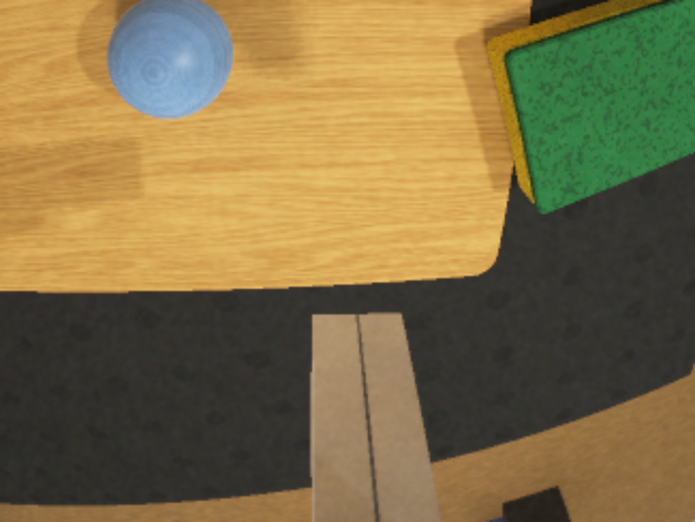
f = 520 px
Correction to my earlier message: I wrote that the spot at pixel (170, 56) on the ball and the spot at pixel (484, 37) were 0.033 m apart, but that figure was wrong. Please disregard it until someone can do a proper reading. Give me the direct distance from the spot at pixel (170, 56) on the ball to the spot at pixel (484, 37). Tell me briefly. Around 0.12 m.
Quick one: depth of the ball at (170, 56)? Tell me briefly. It's 0.14 m away.
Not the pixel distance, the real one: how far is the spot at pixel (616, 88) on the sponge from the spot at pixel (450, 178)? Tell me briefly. ~0.082 m
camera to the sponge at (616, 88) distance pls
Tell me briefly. 0.177 m or so.
